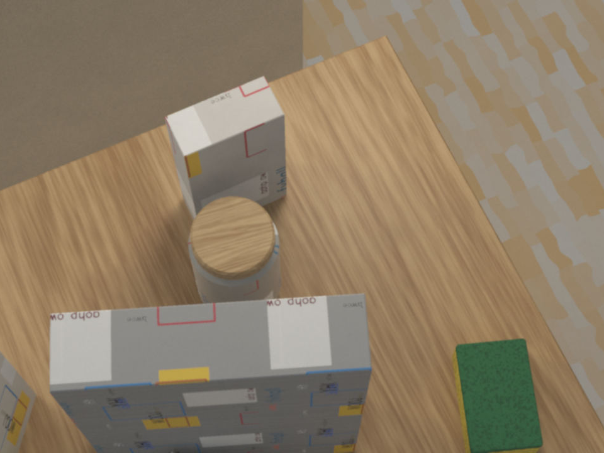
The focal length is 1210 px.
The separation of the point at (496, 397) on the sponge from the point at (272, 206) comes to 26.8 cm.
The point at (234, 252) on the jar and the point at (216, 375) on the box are 20.1 cm apart.
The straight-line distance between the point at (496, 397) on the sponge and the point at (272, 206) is 26.8 cm.
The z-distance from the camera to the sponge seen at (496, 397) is 101.2 cm.
